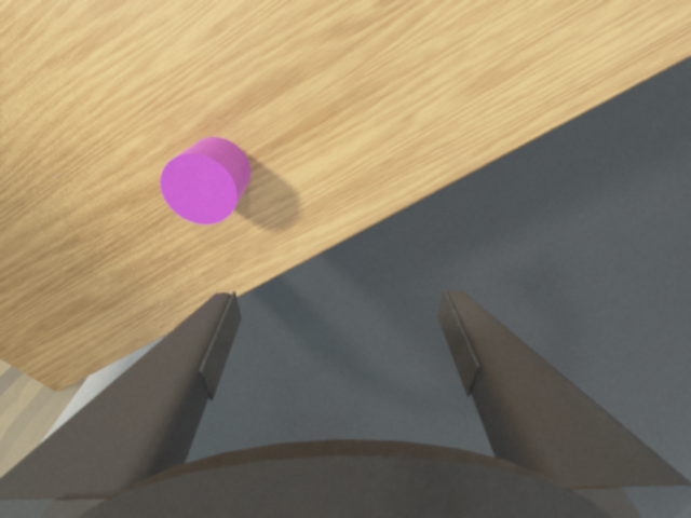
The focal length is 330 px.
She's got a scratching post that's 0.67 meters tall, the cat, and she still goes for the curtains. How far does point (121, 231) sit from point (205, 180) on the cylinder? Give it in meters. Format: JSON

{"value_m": 0.079}

